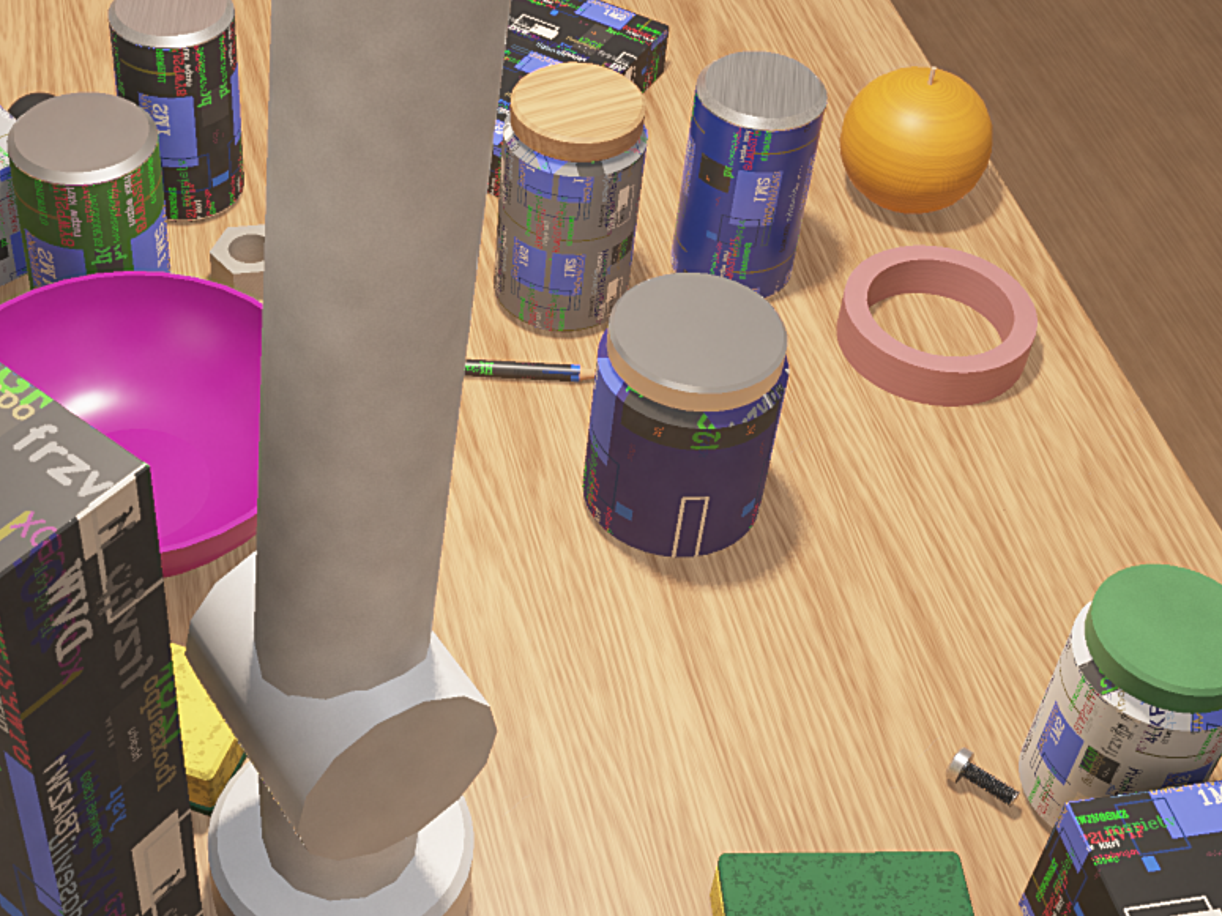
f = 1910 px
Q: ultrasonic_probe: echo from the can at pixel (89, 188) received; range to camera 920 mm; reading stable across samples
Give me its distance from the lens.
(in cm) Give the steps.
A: Depth = 92.0 cm (as stated)
There's nothing to calculate: the depth is 92.0 cm.
